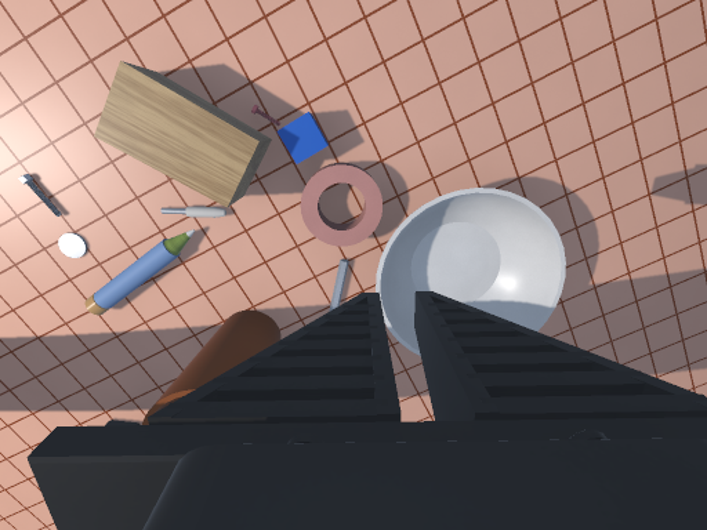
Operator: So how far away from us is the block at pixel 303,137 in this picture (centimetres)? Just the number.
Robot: 23.5
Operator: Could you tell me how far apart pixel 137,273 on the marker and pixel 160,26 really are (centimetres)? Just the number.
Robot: 15.9
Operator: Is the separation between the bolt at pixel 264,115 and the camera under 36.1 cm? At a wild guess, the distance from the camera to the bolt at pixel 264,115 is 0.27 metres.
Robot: Yes
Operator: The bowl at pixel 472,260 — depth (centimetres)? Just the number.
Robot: 28.5
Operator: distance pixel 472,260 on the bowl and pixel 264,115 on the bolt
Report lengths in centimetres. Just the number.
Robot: 17.7
